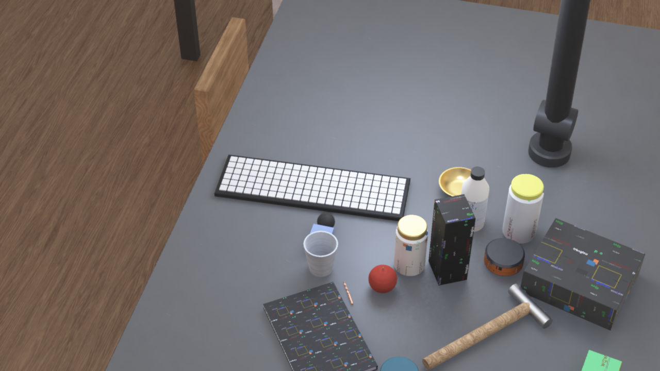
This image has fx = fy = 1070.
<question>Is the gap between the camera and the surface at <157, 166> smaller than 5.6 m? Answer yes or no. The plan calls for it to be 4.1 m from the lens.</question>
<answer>Yes</answer>
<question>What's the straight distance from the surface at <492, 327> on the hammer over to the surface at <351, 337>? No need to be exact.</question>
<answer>About 0.3 m</answer>
